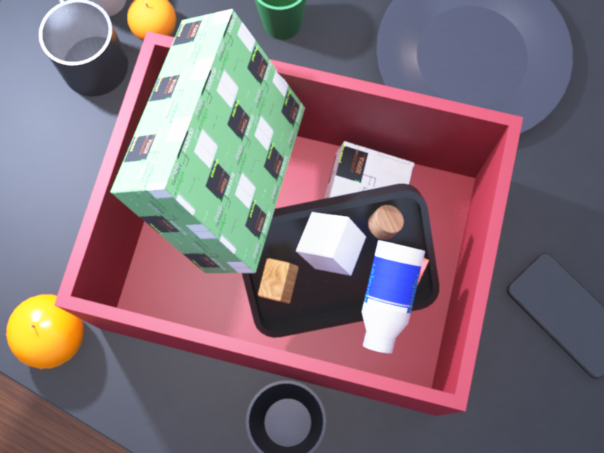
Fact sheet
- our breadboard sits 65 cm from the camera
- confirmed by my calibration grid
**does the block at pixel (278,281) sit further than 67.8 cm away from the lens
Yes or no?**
yes

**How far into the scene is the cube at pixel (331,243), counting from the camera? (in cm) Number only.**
77.1

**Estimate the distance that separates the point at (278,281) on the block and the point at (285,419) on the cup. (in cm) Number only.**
17.4

